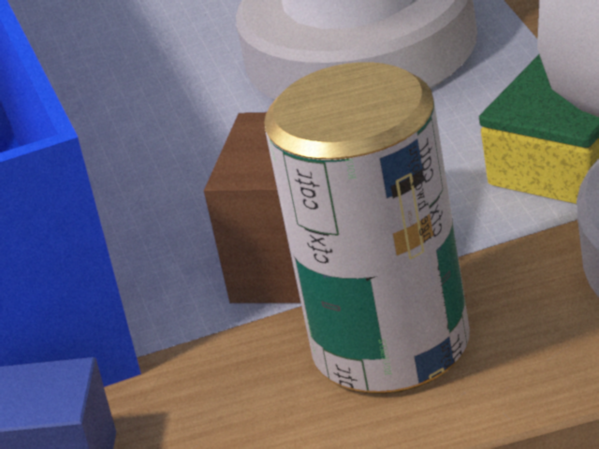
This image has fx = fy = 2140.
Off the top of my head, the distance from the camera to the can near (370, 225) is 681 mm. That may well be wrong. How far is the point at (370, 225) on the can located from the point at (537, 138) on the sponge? I get 156 mm.
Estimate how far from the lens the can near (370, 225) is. The camera is 816 mm from the can near (370, 225).
